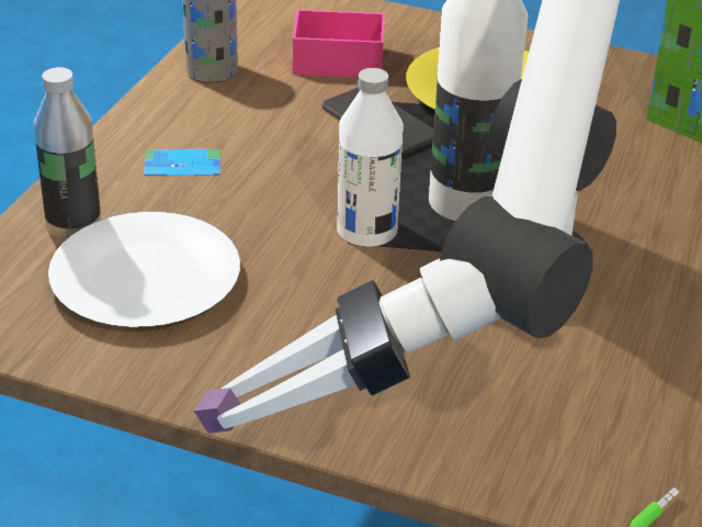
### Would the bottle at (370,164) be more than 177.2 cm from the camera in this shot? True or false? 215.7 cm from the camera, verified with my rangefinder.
true

